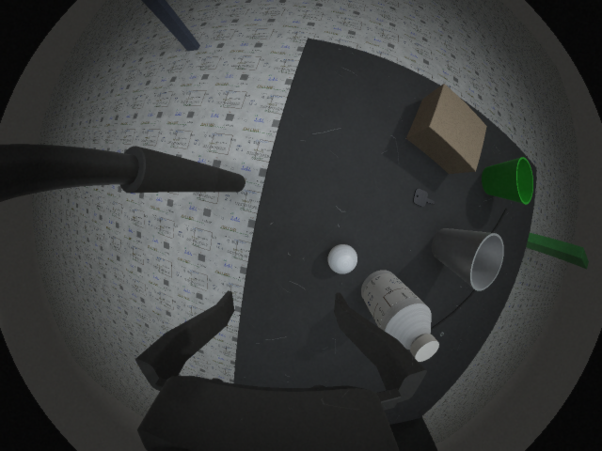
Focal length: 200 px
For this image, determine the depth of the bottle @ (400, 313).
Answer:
Close to 0.189 m.
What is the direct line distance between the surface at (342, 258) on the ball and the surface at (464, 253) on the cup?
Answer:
I get 0.173 m.
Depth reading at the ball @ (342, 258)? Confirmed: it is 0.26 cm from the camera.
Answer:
About 0.255 m, going by the photo. Is 0.26 cm a typo?
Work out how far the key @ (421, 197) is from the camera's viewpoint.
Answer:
0.278 m.
